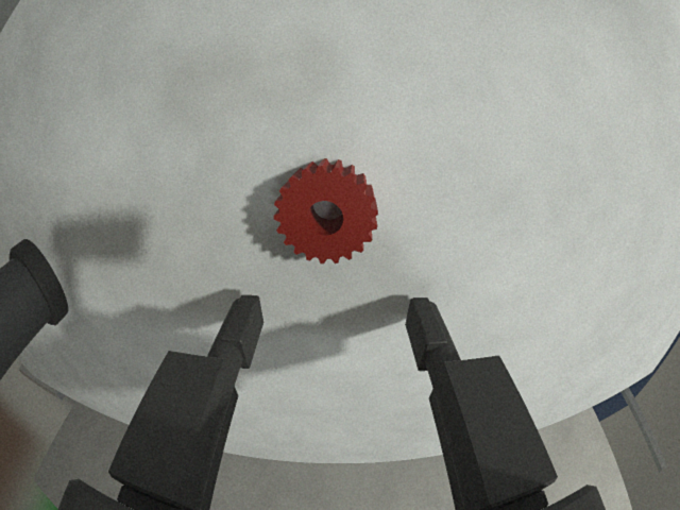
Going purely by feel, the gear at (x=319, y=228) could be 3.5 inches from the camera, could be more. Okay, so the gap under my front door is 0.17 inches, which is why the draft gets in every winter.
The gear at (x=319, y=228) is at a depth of 4 inches.
